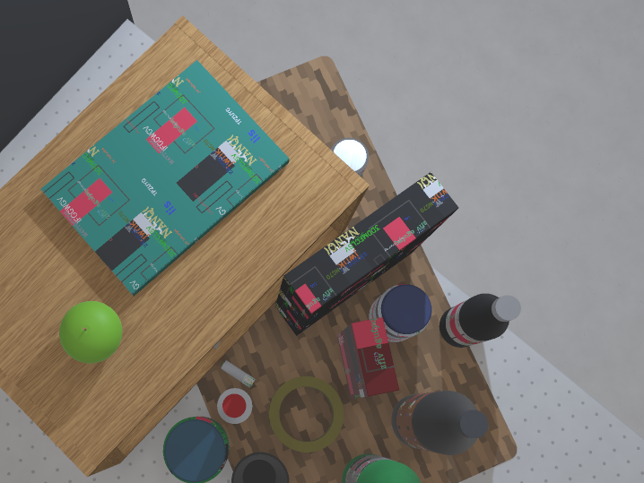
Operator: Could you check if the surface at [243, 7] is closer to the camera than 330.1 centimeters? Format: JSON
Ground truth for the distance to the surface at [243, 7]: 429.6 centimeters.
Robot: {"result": false}
